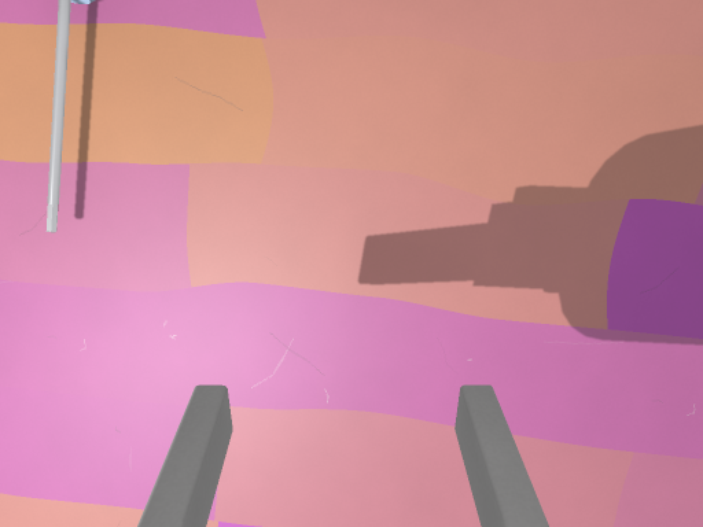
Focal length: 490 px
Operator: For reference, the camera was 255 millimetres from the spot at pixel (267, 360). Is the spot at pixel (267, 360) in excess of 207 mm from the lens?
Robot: yes
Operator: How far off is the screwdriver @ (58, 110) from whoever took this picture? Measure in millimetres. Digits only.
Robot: 226
